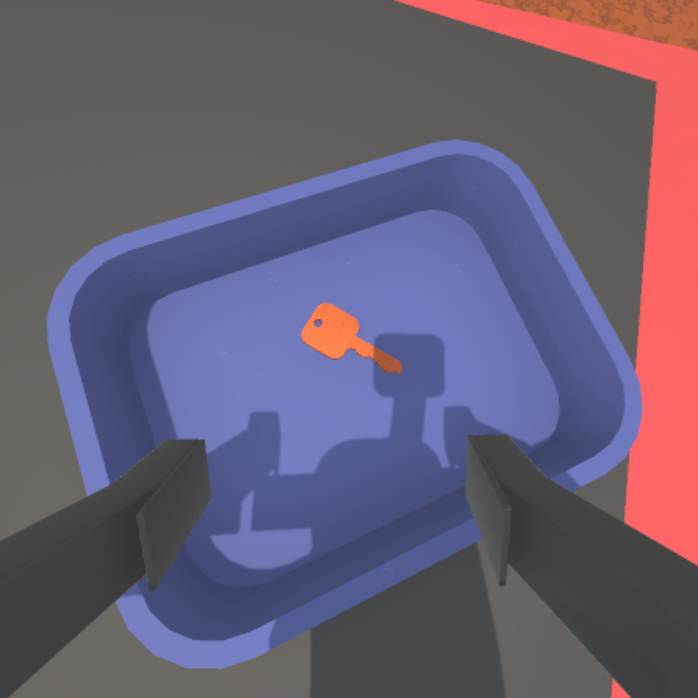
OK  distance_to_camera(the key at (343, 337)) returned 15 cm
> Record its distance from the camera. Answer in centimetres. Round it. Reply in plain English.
In camera coordinates, the key at (343, 337) has a depth of 15 cm.
